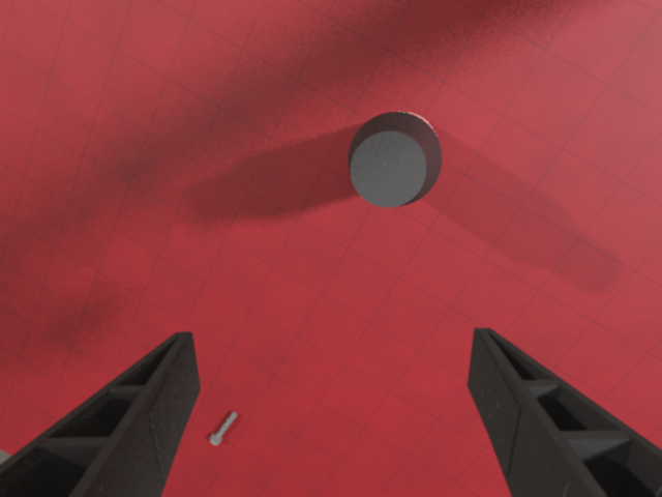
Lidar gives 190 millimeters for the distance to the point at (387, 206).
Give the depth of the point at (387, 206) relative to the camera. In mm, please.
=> 190 millimeters
